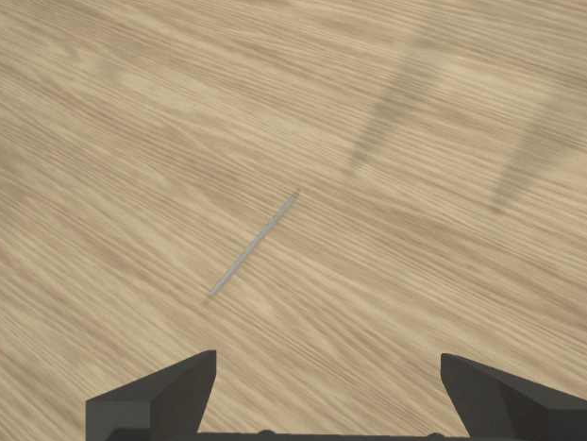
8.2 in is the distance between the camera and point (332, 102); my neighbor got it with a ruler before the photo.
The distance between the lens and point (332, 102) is 8.2 in.
